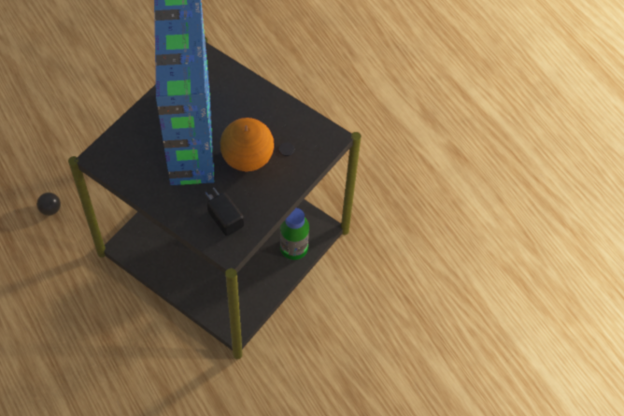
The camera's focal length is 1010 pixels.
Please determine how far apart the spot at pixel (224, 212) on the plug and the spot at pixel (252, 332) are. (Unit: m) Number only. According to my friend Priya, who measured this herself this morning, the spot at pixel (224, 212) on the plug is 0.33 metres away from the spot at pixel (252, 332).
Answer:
0.33
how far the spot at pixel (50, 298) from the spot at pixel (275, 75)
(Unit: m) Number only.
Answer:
0.65
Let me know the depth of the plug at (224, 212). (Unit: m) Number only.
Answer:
1.5
